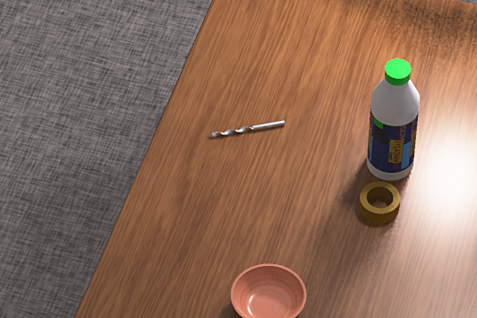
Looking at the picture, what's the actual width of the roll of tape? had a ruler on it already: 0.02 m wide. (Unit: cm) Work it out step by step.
Actual size ≈ 2.0 cm, as given
Answer: 2.0 cm
